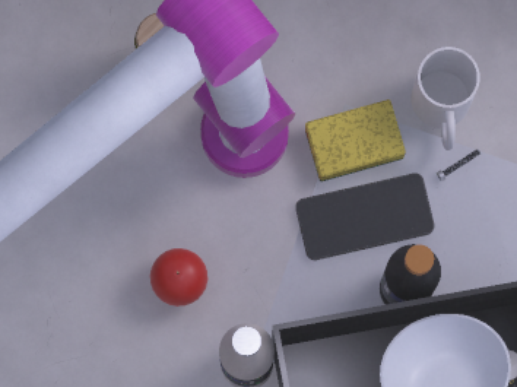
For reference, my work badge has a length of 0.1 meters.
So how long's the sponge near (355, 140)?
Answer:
~0.1 meters
